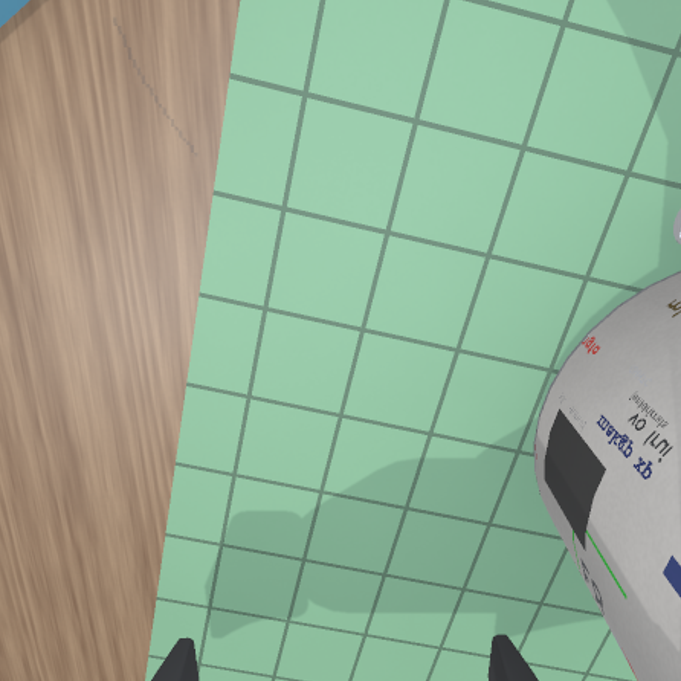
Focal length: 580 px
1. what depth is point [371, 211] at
Roughly 10.5 cm from the viewpoint.
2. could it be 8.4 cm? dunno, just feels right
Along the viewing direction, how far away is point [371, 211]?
The camera is 10.5 cm from point [371, 211].
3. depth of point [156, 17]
Around 9.5 cm.
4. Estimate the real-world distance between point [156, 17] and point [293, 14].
That's roughly 2.3 cm.
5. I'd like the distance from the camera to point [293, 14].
That's 9.4 cm.
